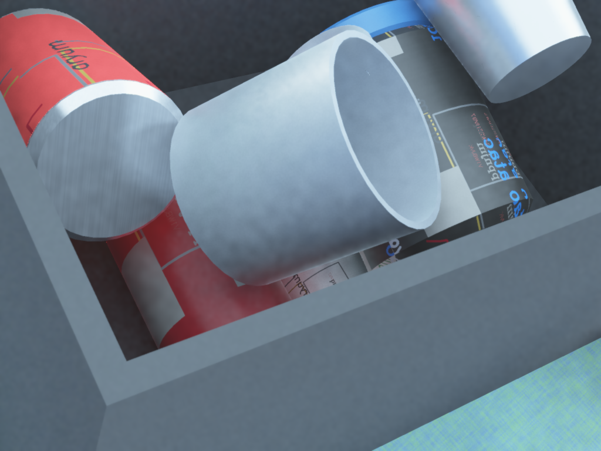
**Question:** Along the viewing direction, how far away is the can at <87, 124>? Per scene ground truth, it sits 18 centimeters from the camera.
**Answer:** 18 centimeters.

